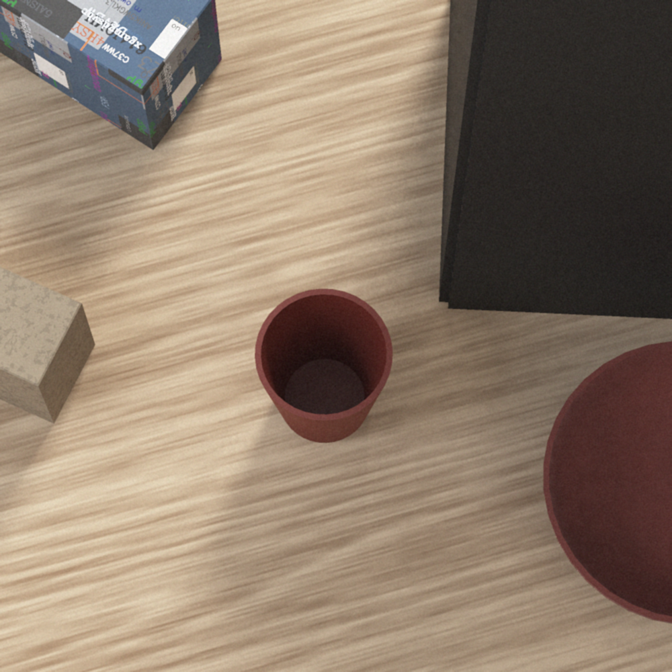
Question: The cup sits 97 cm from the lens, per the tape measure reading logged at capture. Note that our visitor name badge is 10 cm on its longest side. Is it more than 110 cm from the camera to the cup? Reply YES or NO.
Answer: NO

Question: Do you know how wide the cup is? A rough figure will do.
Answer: About 5 cm

